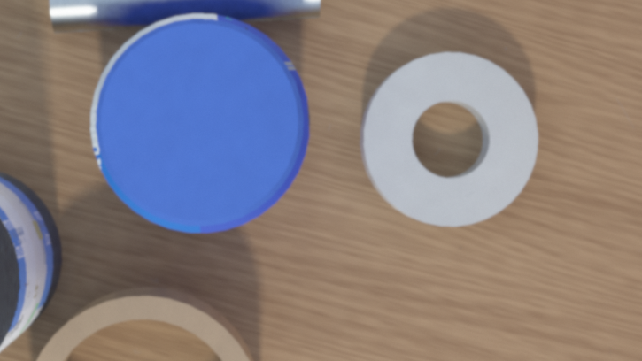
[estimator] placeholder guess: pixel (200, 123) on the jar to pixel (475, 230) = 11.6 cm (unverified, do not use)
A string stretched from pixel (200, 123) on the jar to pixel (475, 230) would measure 15.8 cm.
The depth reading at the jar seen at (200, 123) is 62.7 cm.
